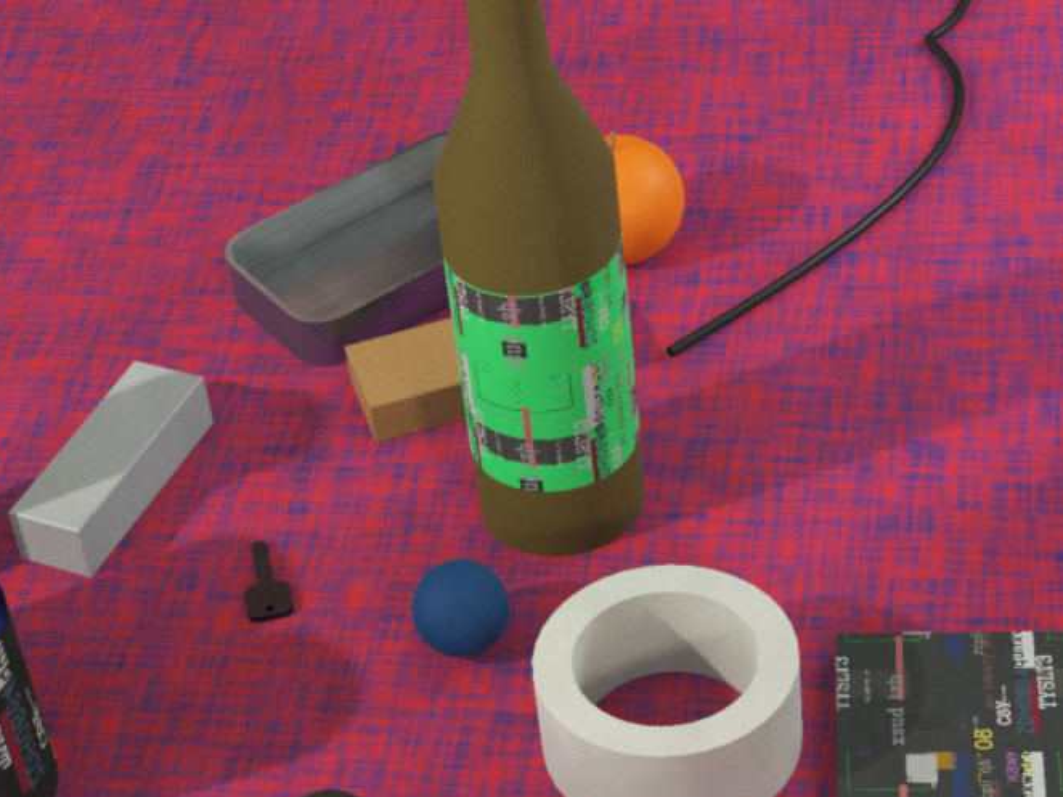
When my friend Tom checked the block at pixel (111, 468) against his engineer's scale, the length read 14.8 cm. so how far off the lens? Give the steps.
Actual span ≈ 14.8 cm, as given
Endpoints: (36, 562), (185, 373)
Span in pixels = √((185 - 36)² + (562 - 373)²) = 241 px
Focal length ≈ 2760 px
Depth = focal length · actual span / span in pixels = 2760 · 14.8 / 241 = 169.5 cm
